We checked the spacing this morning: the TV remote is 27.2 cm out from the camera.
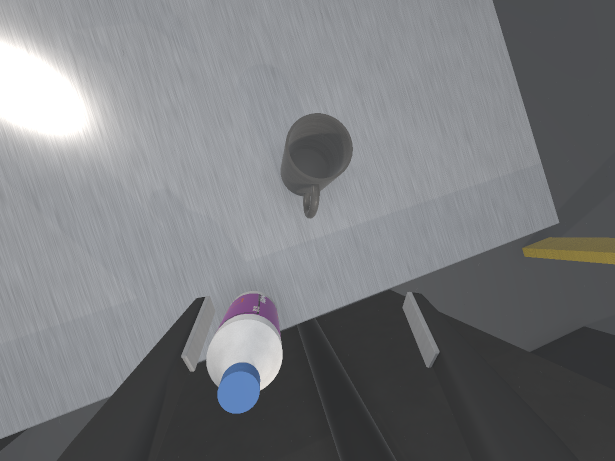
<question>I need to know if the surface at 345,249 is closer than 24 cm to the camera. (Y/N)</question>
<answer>N</answer>
